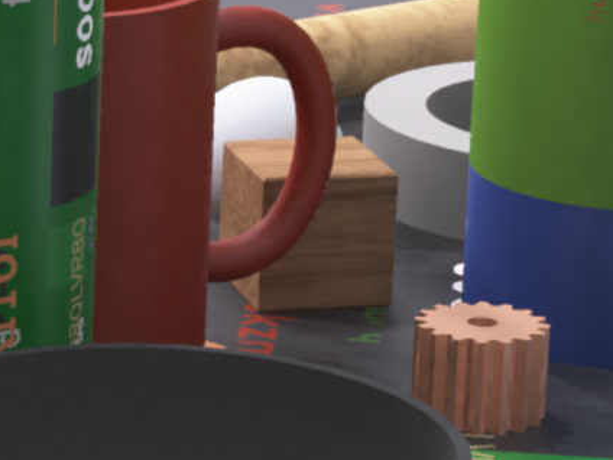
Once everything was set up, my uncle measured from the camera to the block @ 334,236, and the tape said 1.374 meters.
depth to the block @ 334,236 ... 1.374 meters
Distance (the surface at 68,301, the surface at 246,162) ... 0.21 meters
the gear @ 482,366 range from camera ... 1.271 meters
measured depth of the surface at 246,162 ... 1.379 meters
